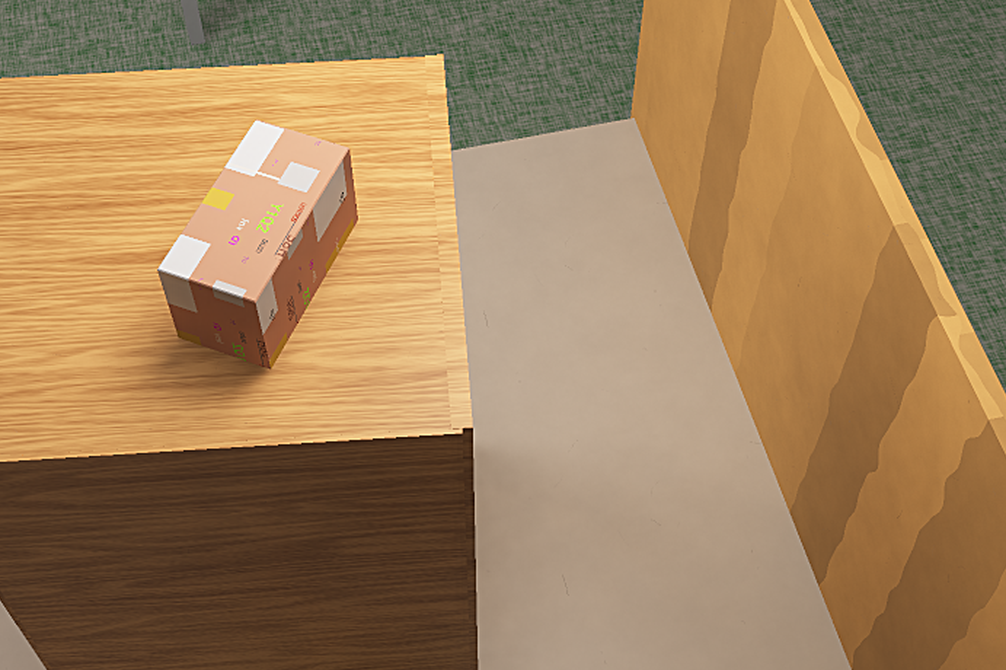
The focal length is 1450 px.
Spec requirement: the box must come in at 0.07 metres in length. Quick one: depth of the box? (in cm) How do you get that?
Physical size ≈ 14.9 cm
Edges: (199, 344), (319, 139)
Apparent size = sqrt((319 - 199)^2 + (344 - 139)^2) = 238 px
Depth = focal length * physical size / apparent size = 1450 * 14.9 / 238 = 90.8 cm
